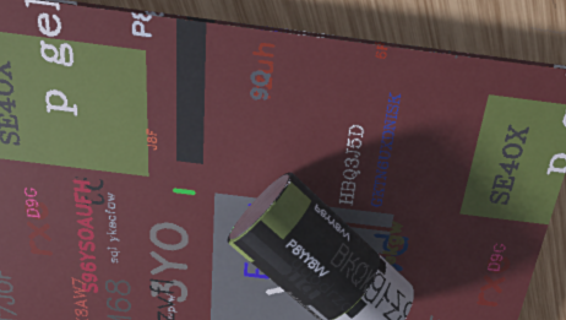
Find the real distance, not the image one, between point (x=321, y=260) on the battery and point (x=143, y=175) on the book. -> About 6.1 centimetres.
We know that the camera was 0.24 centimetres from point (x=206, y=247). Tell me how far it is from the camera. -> About 16.3 centimetres, going by the photo. Is 0.24 centimetres a typo?
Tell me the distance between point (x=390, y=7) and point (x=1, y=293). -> About 15.3 centimetres.
